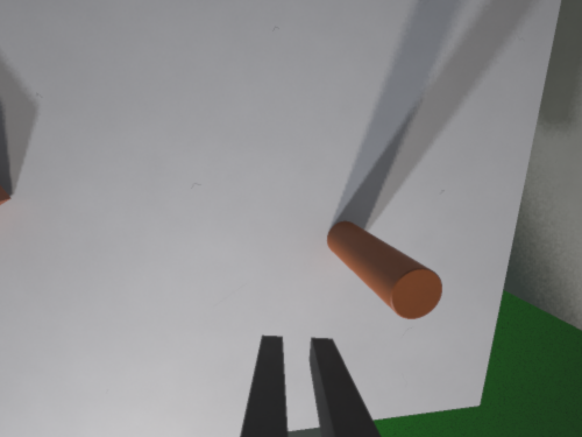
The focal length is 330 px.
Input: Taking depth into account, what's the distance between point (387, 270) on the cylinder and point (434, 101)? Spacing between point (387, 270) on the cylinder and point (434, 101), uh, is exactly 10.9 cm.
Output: 10.9 cm
